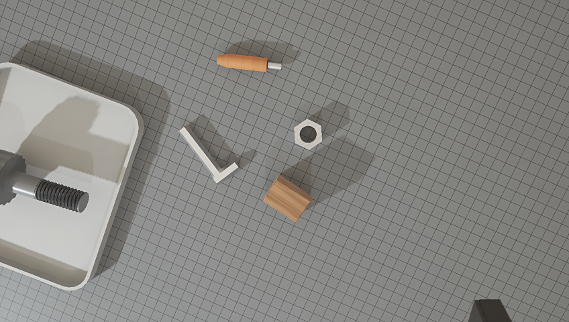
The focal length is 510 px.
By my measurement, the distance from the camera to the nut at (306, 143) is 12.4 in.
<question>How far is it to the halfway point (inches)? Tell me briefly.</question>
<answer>That would be 6.2 in.</answer>
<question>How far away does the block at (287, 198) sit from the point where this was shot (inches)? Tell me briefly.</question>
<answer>The depth is 12.1 in.</answer>
